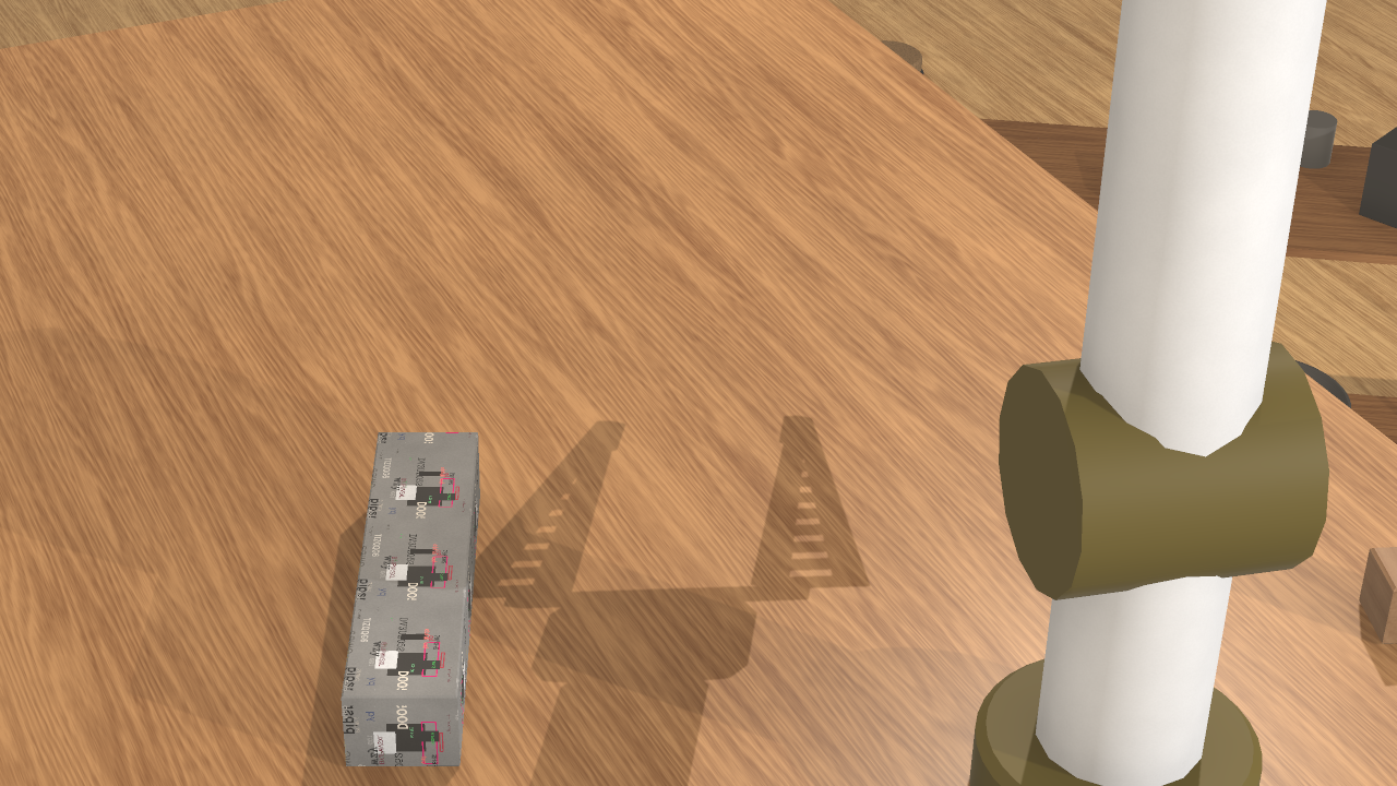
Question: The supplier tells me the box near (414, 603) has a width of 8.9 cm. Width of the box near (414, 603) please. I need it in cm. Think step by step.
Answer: Real span ~ 8.9 cm (as stated)
So the width is 8.9 cm.
